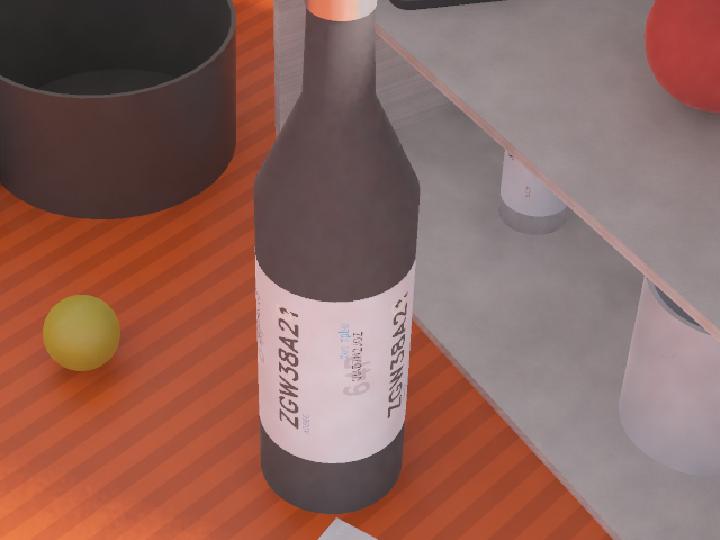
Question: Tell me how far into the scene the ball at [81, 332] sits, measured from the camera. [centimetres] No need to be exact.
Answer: 83 cm

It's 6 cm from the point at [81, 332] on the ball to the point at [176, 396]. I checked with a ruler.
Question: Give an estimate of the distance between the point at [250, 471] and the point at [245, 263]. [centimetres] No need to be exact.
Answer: 16 cm

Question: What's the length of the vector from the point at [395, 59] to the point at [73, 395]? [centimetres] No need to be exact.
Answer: 29 cm

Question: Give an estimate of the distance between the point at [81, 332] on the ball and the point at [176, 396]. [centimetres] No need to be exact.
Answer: 6 cm

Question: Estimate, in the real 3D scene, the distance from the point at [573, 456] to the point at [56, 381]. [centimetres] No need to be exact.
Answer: 27 cm

